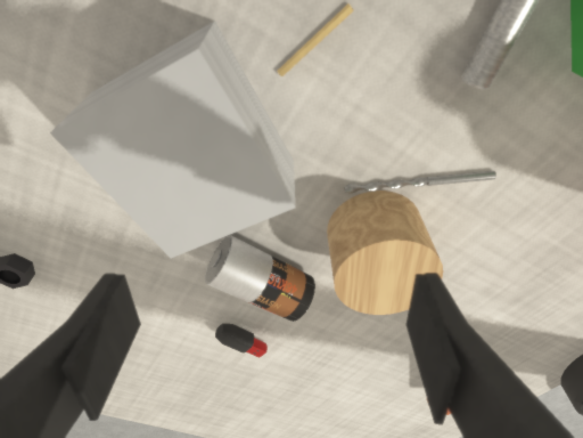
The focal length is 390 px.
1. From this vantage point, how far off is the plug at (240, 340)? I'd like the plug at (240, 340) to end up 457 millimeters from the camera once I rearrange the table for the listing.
236 millimeters
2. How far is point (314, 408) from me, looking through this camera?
312 millimeters
